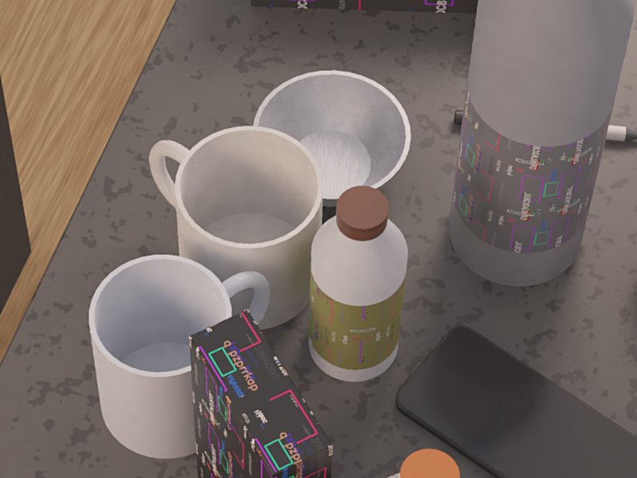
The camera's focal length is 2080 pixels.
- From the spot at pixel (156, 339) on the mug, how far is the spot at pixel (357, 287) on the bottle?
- 16 centimetres
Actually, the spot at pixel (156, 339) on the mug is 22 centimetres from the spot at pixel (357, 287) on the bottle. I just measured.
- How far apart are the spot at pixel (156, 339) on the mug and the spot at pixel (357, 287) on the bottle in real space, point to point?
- 22 centimetres
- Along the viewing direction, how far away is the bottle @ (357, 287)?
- 167 centimetres
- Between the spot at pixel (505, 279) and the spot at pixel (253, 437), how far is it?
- 43 centimetres
